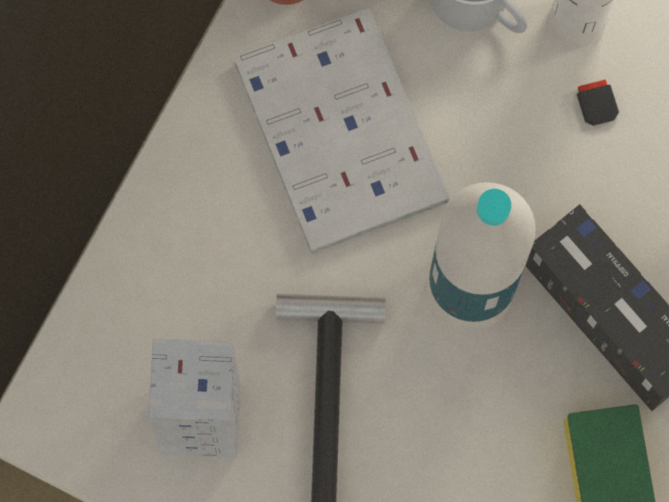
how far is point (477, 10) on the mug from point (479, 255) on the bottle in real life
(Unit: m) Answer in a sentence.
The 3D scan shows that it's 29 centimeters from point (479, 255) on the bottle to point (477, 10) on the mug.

It comes to 0.29 m.

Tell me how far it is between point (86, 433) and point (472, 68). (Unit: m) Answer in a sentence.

It comes to 0.44 m.

